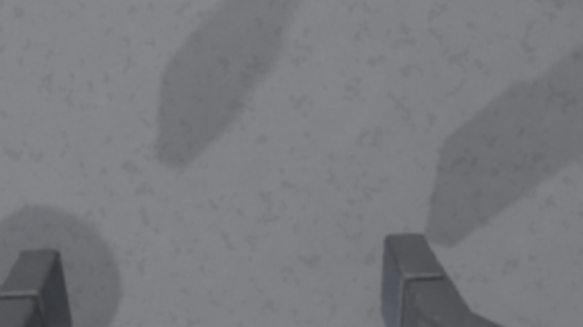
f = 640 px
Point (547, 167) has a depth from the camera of 0.149 m.
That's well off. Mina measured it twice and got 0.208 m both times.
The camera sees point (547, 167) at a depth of 0.208 m.
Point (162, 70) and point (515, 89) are 0.115 m apart.
